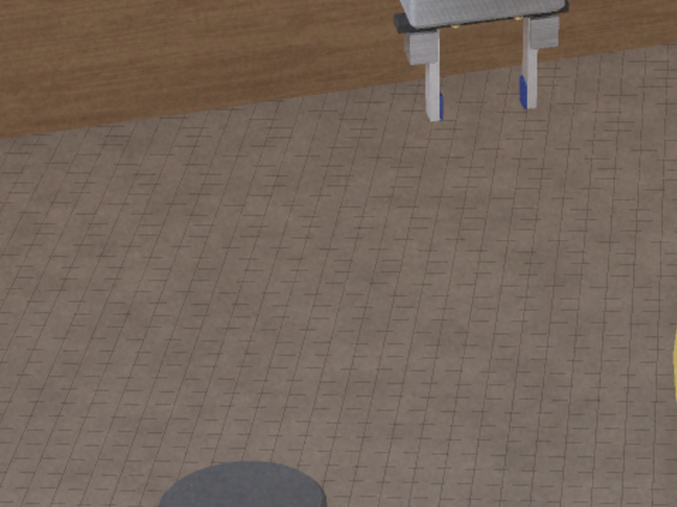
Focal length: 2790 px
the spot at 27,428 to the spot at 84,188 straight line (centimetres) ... 58
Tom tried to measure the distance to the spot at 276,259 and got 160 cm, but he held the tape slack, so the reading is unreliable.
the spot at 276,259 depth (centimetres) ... 309
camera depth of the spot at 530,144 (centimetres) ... 335
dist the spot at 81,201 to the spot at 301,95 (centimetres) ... 39
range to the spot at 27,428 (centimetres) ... 276
